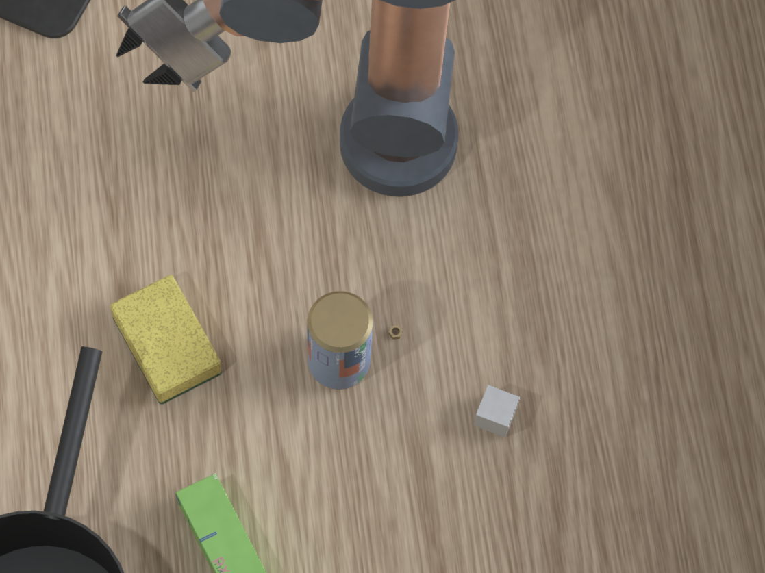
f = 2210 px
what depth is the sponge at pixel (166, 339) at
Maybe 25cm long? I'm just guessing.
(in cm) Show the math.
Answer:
Real span ≈ 11.9 cm
Edges: (139, 289), (193, 388)
Apparent span = √((193 − 139)² + (388 − 289)²) = 113 px
Distance = focal length × real span ÷ apparent span = 2210 × 11.9 ÷ 113 = 232.7 cm
